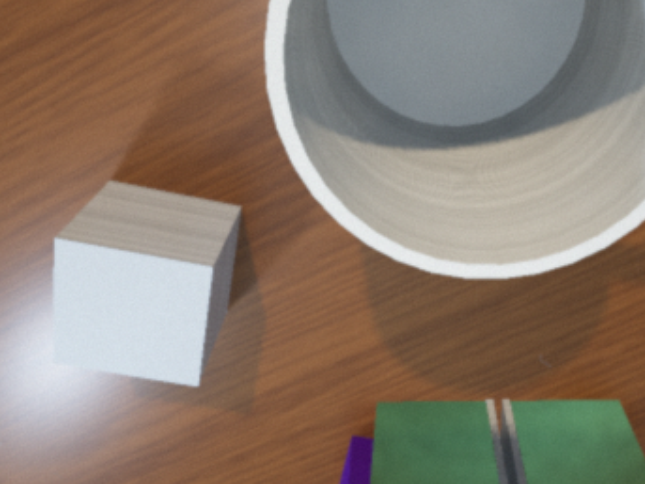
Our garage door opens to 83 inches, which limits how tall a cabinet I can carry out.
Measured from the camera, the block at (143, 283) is 8 inches away.
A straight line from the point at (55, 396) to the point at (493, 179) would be 8 inches long.
